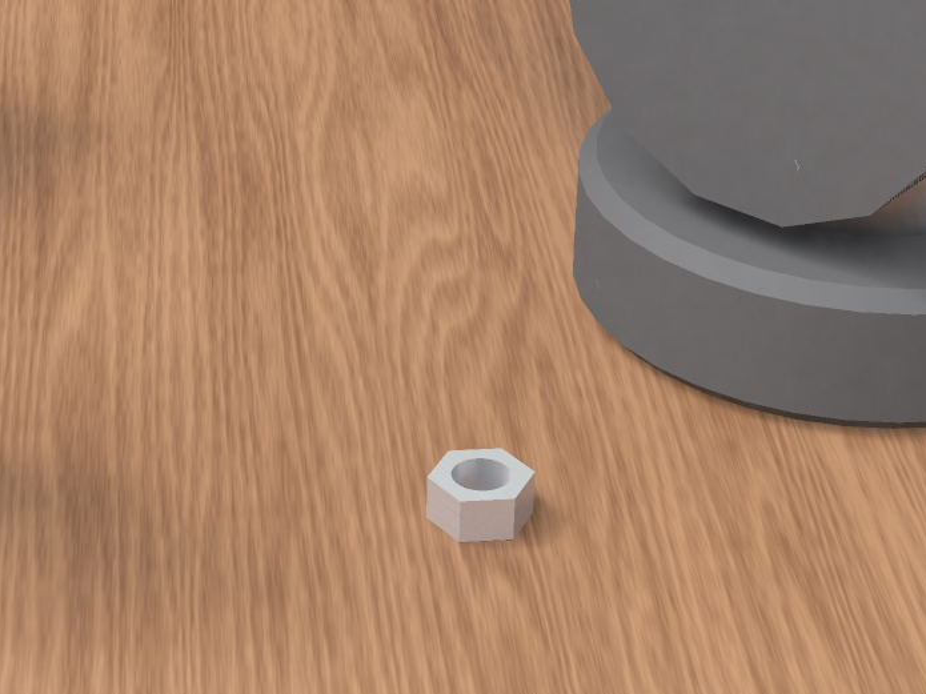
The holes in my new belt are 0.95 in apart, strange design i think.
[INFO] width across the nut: 0.9 in.
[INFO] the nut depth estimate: 20.1 in.
